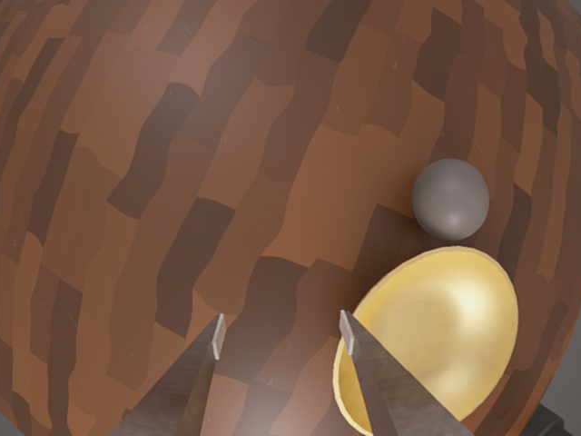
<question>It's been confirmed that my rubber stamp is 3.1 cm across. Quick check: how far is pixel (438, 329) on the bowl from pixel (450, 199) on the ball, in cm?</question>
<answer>11.5 cm.</answer>
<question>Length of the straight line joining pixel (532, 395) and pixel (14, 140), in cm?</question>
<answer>64.7 cm.</answer>
